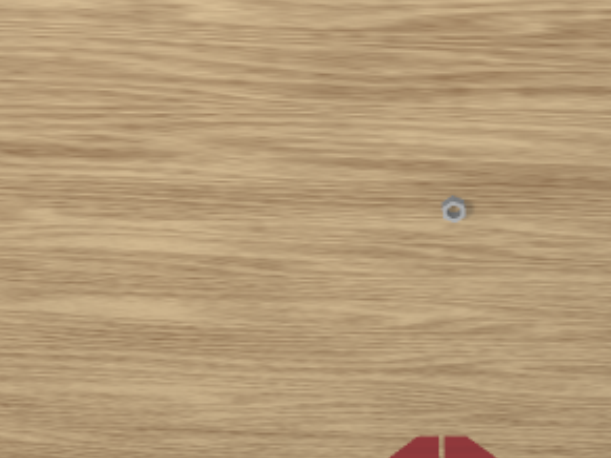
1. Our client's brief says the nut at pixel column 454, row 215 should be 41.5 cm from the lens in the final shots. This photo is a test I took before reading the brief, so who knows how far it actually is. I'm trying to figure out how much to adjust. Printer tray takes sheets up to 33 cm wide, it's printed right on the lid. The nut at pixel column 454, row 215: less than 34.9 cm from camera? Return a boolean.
true
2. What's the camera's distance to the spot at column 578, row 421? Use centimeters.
Estimated at 35.8 cm.
